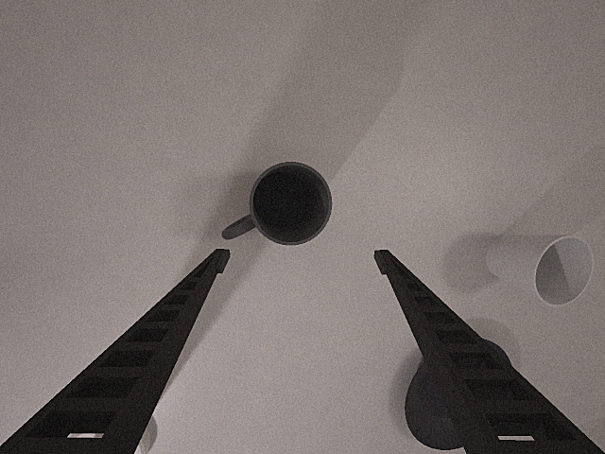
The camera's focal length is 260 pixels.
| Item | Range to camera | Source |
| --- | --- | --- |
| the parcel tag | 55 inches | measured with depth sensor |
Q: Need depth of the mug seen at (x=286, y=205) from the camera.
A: 12.4 inches
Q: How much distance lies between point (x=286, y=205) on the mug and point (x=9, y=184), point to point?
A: 11.3 inches
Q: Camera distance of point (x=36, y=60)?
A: 9.9 inches
